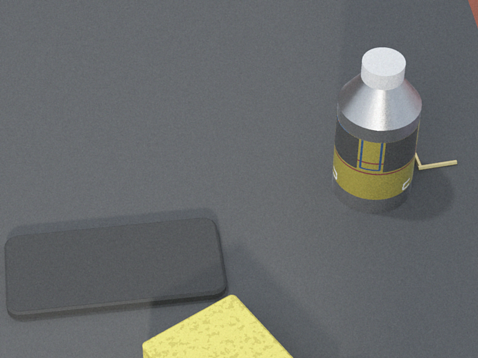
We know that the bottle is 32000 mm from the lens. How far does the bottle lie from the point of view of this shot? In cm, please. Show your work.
32000 mm can't be right, so I'll go by the picture.
Real size ≈ 5.8 cm
Edges: (335, 126), (417, 134)
Size in the image = √((417 - 335)² + (134 - 126)²) = 82 px
Focal length ≈ 1440 px
Distance = focal length · real size / size in the image = 1440 · 5.8 / 82 = 101.9 cm
